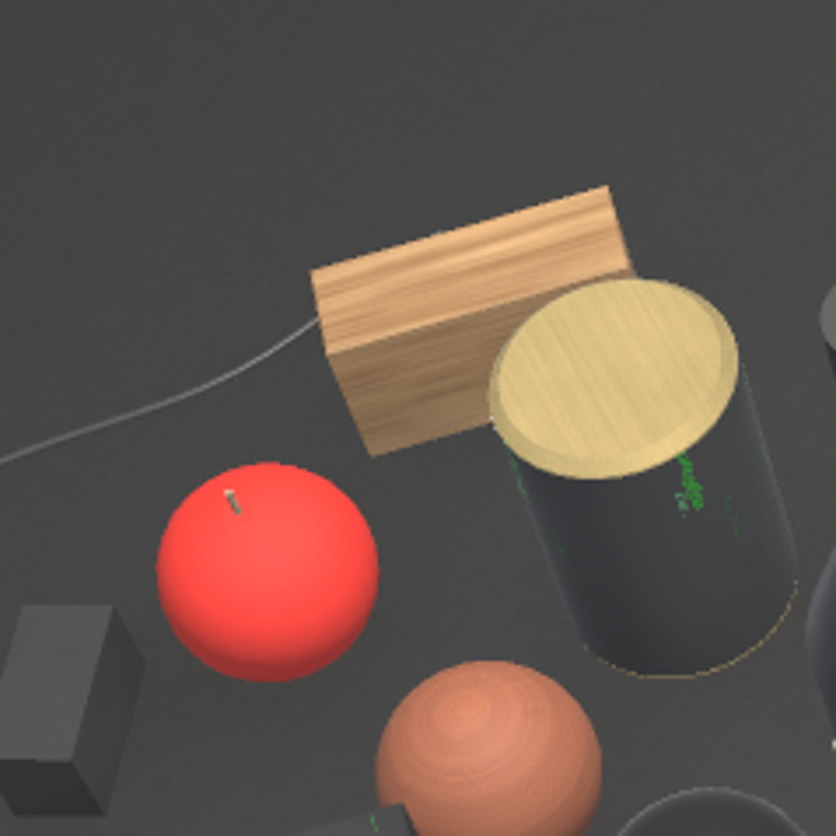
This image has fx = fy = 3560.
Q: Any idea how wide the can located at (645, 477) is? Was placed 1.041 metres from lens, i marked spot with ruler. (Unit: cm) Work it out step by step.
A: Distance = 104.1 cm, as given
Endpoints: (533, 517), (762, 441)
Span in the image = √((762 - 533)² + (517 - 441)²) = 241 px
Physical span = distance · span in the image / focal length = 104.1 · 241 / 3560 = 7.0 cm
